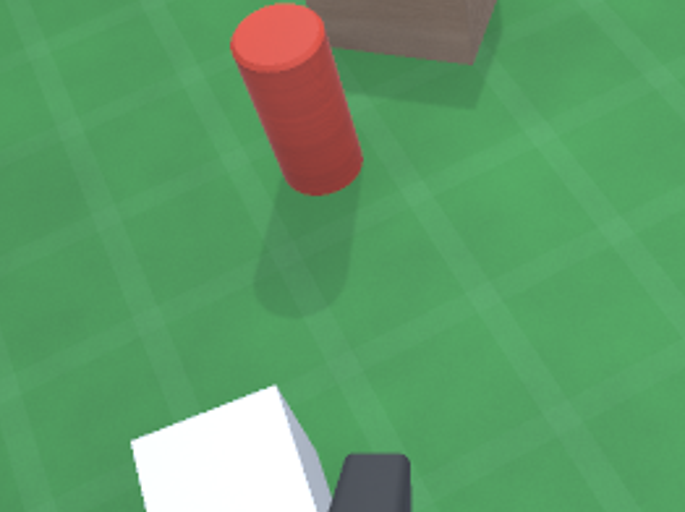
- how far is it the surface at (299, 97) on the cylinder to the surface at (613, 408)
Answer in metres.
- 0.1 m
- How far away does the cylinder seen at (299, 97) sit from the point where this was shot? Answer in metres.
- 0.226 m
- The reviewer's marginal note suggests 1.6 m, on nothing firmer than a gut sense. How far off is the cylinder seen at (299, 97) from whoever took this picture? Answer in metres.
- 0.226 m
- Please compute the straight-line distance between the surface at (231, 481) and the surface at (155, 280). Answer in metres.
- 0.085 m
